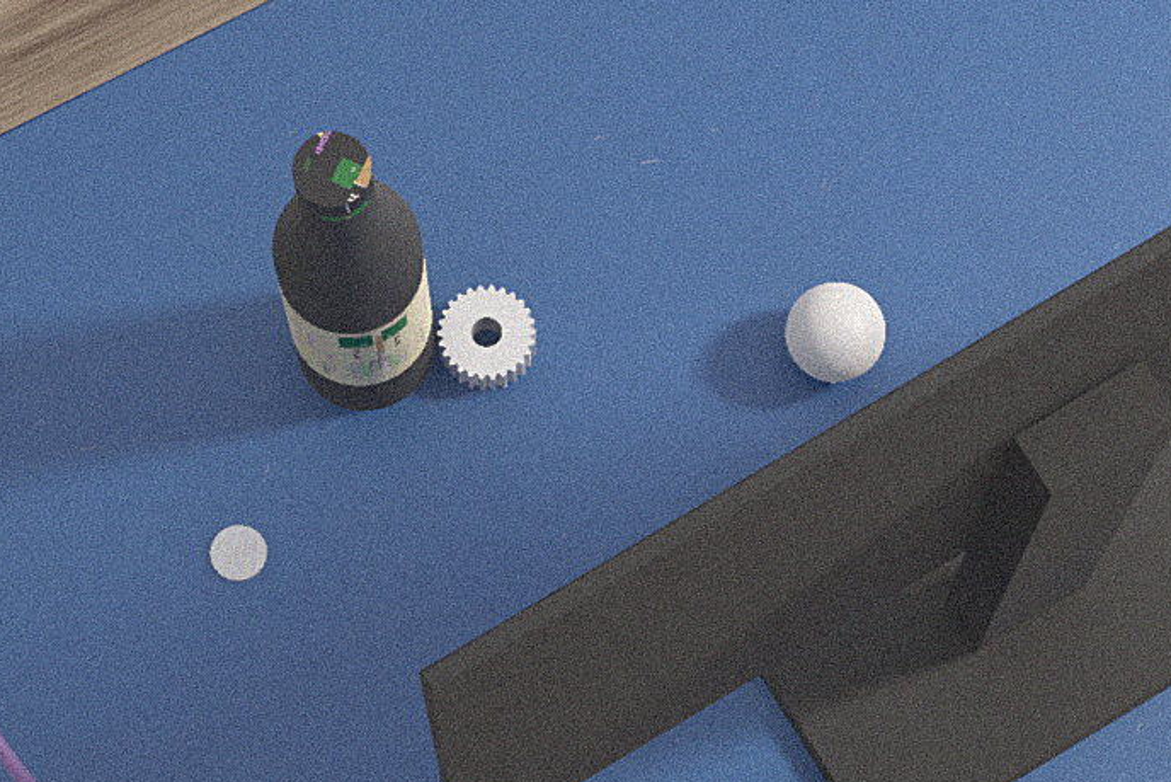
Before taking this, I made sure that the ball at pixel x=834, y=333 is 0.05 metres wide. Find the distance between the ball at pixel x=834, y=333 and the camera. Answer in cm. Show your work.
True size: about 5.0 cm (from the question)
Endpoints: (787, 332), (884, 332)
Size in the image = 884 - 787 = 97 px
Focal length: about 3810 px
Depth = focal length * true size / size in the image = 3810 * 5.0 / 97 = 196.4 cm
